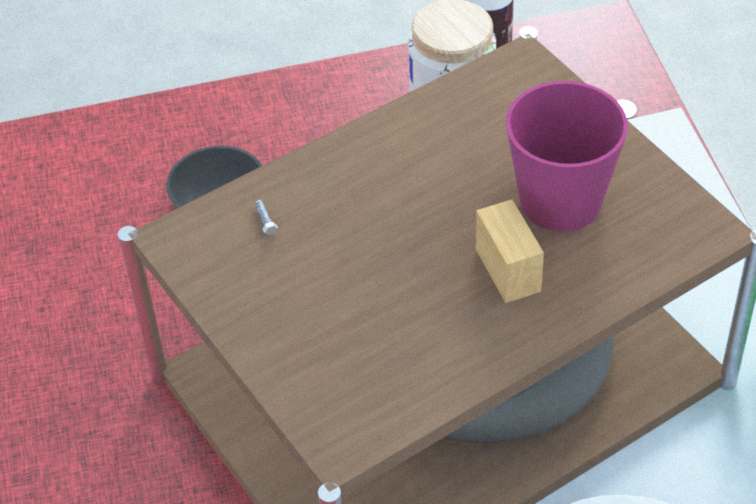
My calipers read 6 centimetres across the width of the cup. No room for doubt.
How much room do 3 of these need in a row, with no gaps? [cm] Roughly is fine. 18 centimetres
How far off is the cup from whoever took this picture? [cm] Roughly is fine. about 92 centimetres
